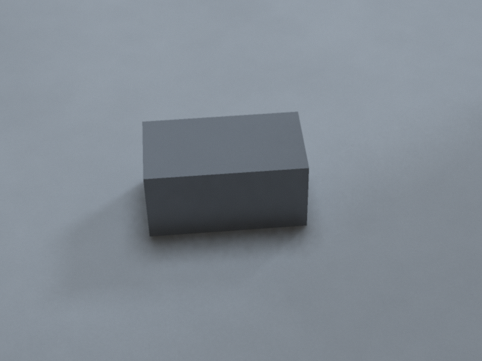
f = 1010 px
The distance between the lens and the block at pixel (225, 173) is 0.361 m.
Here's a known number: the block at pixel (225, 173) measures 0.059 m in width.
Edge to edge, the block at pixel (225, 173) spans 0.059 m.
